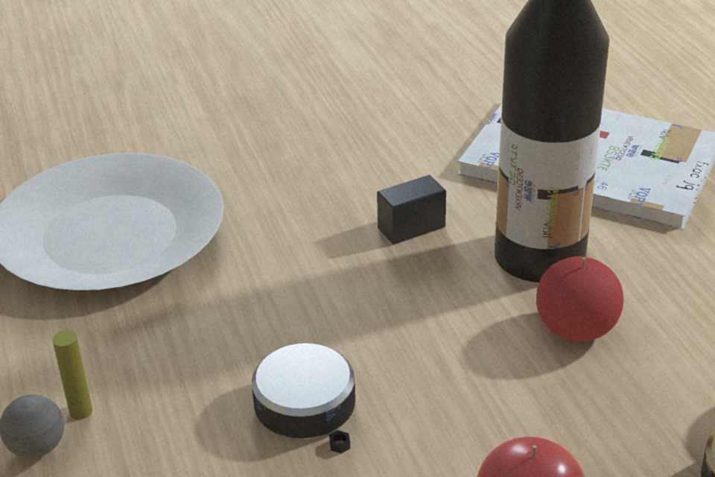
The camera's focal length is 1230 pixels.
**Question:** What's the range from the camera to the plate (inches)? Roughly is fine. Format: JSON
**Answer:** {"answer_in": 49}

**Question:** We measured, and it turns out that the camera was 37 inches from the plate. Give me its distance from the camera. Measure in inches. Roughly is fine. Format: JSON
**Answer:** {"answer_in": 37}

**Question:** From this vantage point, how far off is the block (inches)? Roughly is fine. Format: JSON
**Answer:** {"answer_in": 35}

